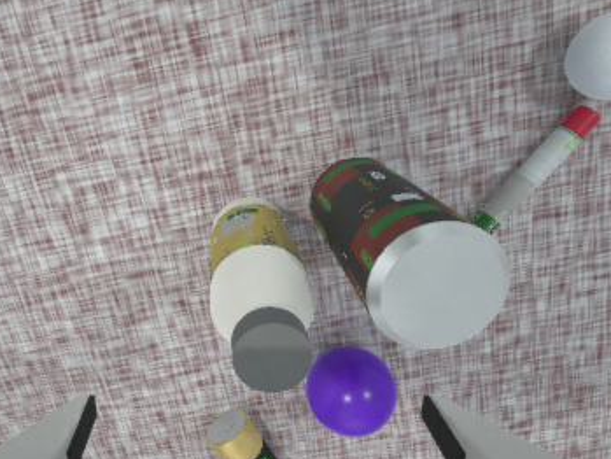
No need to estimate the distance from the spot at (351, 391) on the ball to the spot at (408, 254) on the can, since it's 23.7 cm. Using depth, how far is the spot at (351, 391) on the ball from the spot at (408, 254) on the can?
23.7 cm
